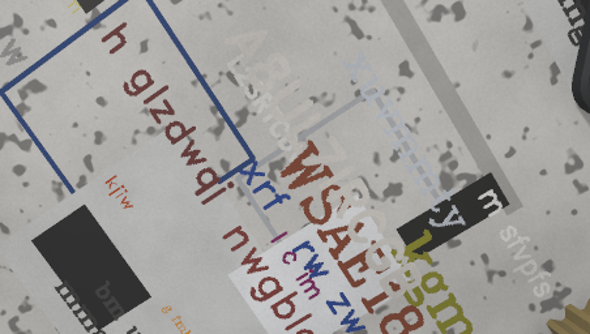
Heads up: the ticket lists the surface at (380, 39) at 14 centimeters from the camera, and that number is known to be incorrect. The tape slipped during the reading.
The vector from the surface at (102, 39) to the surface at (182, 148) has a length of 4.6 centimeters.
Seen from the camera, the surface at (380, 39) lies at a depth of 18.9 centimeters.
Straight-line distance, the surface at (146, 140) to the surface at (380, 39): 8.7 centimeters.
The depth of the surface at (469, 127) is 19.5 centimeters.
